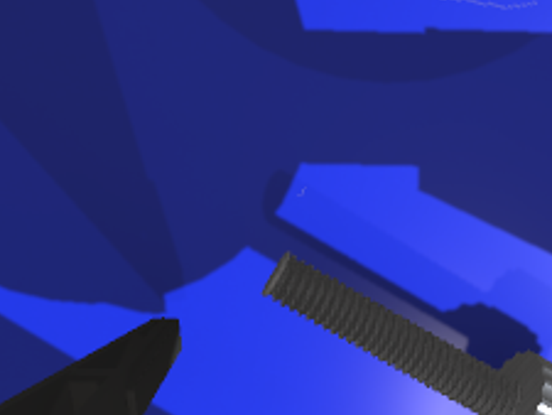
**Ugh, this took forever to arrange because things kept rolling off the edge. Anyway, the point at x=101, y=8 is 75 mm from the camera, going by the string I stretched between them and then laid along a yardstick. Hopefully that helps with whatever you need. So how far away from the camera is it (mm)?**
75 mm.

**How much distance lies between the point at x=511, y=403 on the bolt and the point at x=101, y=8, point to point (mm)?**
68 mm.

